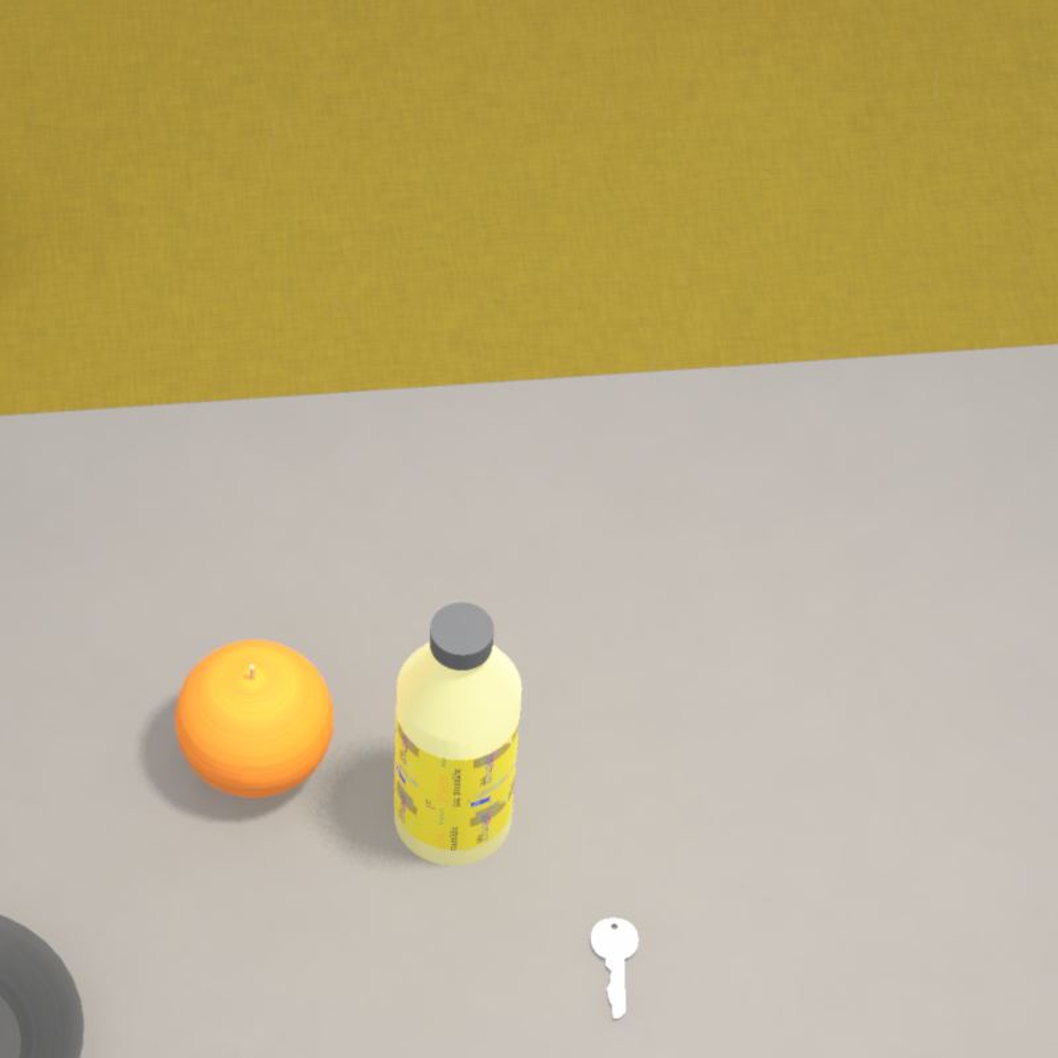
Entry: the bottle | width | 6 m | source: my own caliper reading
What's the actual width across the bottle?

That 6 m doesn't fit this picture. I'd estimate 6 centimeters.

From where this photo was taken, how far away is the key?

165 centimeters

